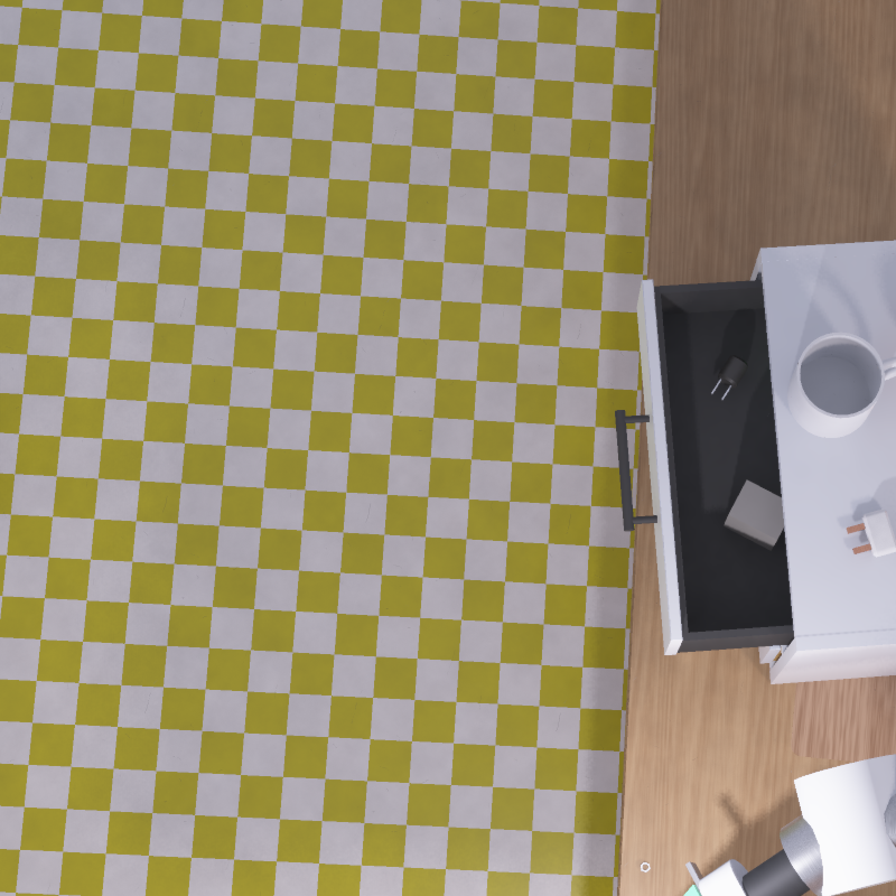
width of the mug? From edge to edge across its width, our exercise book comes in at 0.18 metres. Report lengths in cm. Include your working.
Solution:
Depth ≈ 266.5 cm
Edge pixels: (804, 350), (872, 406)
Size in the image = sqrt((872 - 804)^2 + (406 - 350)^2) = 88 px
Focal length ≈ 2610 px
Physical size = depth * size in the image / focal length = 266.5 * 88 / 2610 = 9.0 cm
